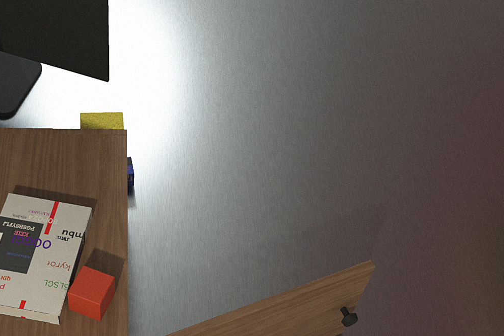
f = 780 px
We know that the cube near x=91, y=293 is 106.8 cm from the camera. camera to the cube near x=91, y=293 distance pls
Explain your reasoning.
Distance = 106.8 cm (your figure)
So the depth is 106.8 cm.
